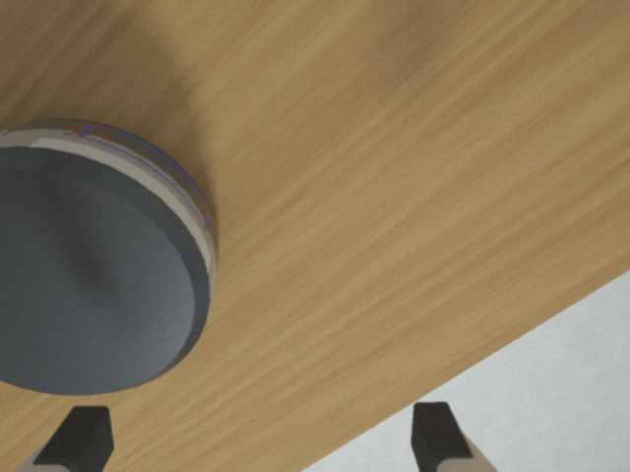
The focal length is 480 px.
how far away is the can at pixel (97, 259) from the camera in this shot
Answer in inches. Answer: 5 inches
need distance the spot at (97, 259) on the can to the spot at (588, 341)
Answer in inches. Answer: 62.1 inches
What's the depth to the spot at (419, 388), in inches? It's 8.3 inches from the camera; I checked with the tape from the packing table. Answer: 8.3 inches
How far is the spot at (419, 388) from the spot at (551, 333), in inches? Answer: 53.1 inches
